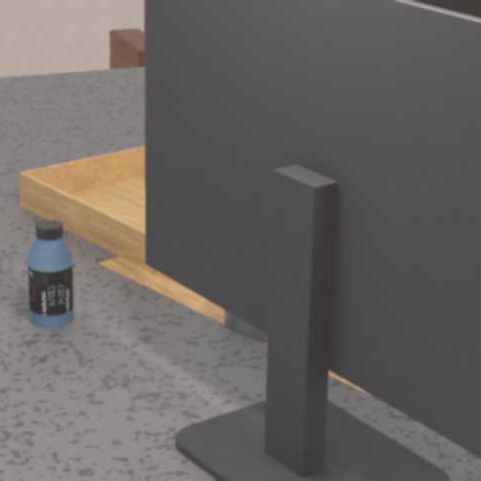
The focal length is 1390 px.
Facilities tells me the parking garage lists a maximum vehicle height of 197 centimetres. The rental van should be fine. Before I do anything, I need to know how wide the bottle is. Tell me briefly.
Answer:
About 5 centimetres.
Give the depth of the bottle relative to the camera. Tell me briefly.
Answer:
Depth: 150 centimetres.
